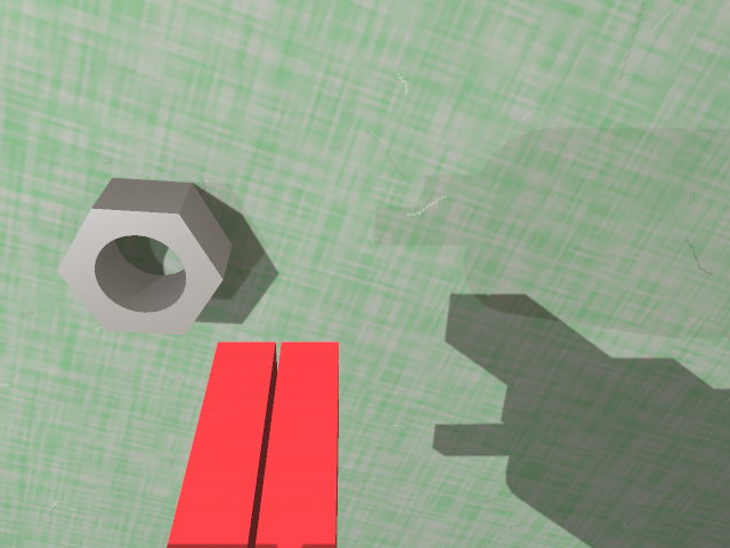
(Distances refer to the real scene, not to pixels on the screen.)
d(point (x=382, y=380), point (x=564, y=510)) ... 0.082m
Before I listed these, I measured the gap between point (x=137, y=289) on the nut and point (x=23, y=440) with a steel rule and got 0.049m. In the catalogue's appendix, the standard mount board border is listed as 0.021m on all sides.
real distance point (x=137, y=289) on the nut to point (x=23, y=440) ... 0.049m
